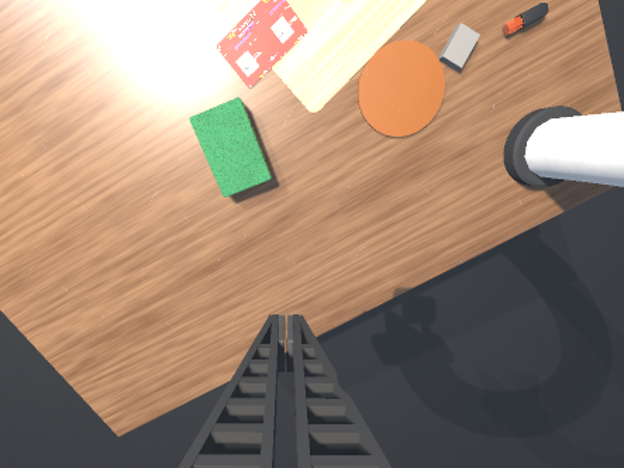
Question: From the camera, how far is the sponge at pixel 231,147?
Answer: Around 375 millimeters.

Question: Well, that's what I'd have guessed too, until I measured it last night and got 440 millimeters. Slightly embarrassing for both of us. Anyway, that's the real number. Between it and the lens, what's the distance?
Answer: 440 millimeters.

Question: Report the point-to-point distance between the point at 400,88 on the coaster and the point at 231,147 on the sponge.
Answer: Around 236 millimeters.

